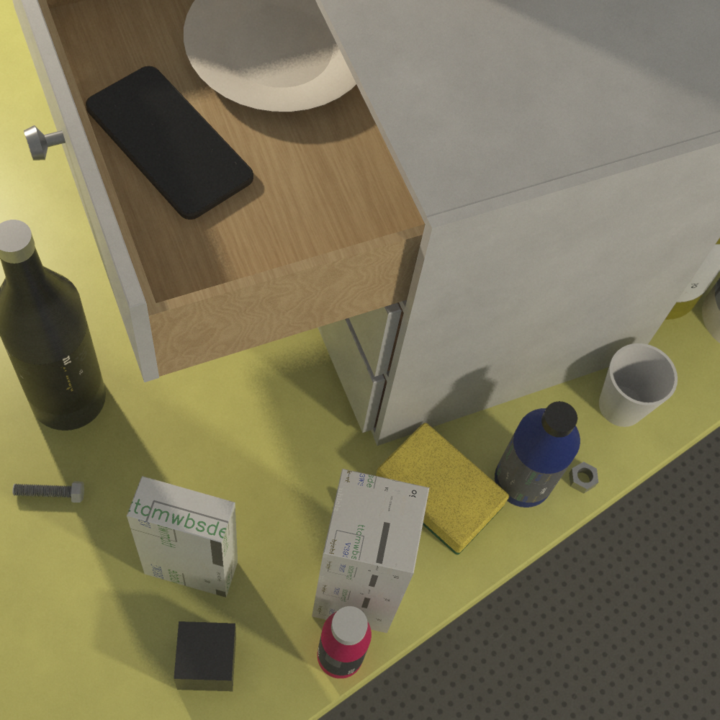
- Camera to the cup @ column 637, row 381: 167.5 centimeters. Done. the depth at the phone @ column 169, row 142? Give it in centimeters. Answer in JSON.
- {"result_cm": 134.8}
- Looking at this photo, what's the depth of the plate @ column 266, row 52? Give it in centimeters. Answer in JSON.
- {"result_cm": 142.9}
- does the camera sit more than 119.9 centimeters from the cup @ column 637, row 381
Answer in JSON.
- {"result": true}
